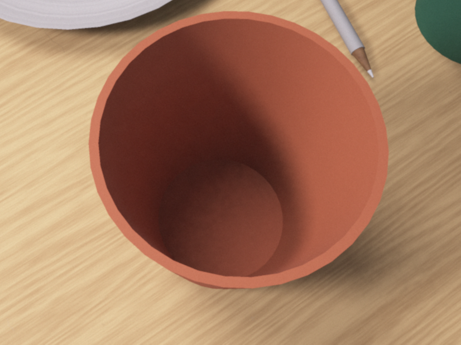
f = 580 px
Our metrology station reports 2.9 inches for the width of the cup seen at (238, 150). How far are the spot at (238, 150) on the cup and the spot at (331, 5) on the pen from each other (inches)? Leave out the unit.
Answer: 3.3
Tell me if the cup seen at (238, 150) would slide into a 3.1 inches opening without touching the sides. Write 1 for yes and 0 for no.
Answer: 1
